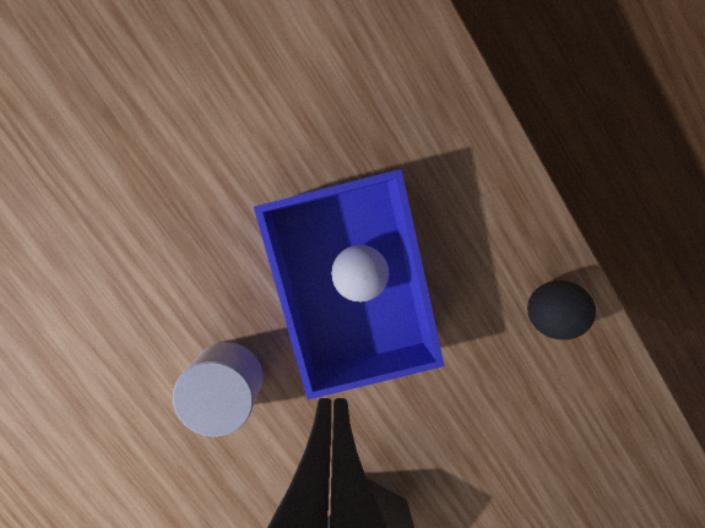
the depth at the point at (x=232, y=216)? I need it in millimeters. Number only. 282
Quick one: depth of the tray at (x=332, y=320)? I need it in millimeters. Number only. 295
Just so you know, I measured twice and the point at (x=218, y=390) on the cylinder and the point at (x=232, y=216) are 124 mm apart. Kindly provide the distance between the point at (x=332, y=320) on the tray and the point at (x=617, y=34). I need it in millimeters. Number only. 454
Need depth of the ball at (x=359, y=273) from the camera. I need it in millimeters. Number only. 252
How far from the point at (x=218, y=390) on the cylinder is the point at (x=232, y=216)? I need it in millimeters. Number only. 124
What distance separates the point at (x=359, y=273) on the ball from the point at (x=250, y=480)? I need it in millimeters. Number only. 204
